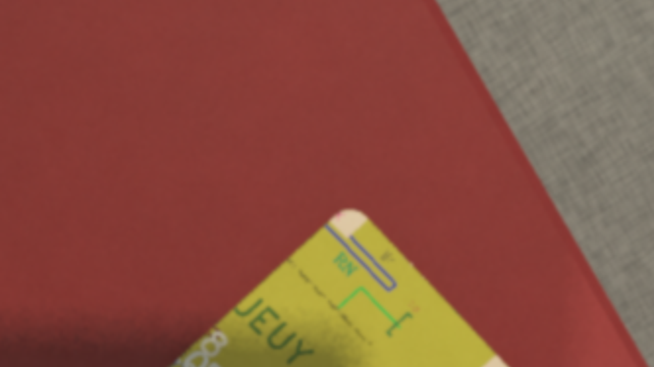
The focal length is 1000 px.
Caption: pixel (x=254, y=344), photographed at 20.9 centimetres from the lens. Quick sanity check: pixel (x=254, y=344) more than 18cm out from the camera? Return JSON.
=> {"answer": true}
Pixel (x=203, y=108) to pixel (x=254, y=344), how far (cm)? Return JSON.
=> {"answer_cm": 5}
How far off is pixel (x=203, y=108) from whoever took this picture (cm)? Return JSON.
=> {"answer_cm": 20.1}
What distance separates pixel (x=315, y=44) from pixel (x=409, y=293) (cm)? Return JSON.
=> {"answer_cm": 5.5}
